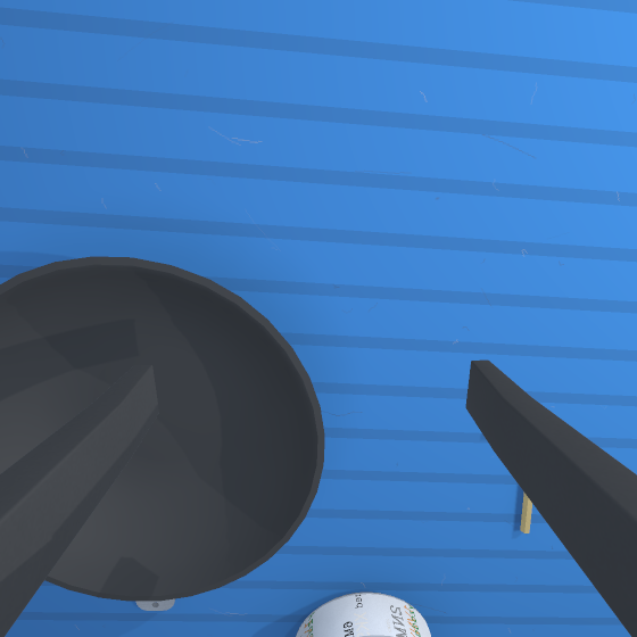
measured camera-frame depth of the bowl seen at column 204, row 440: 0.228 m
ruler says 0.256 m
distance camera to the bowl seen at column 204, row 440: 0.256 m
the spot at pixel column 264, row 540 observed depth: 0.233 m
